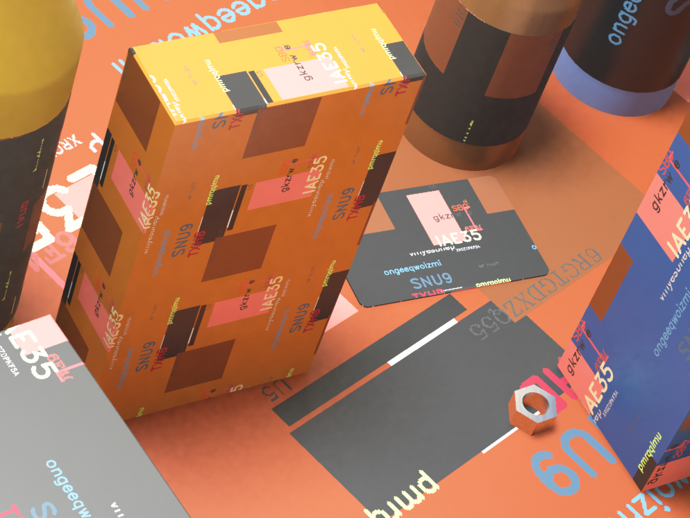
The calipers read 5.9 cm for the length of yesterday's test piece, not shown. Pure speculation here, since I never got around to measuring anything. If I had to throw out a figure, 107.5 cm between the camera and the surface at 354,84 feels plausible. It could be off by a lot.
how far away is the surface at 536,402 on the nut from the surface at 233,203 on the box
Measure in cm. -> 18.2 cm
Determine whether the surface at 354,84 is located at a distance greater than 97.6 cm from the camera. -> no
